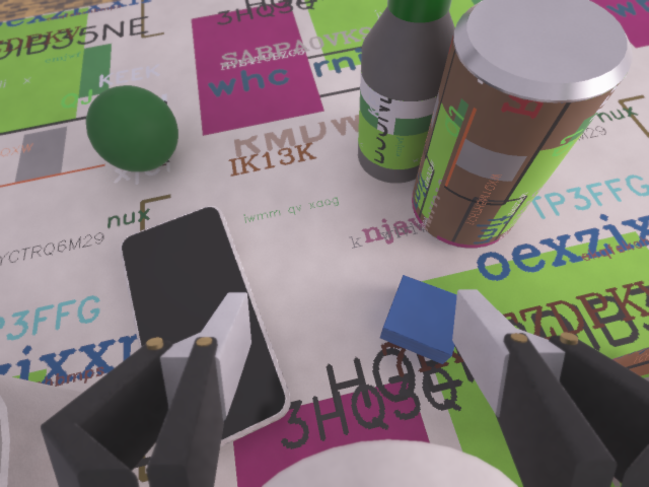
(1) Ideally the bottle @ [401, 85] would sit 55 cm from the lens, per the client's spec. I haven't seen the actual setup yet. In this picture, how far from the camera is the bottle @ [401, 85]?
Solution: around 19.7 cm
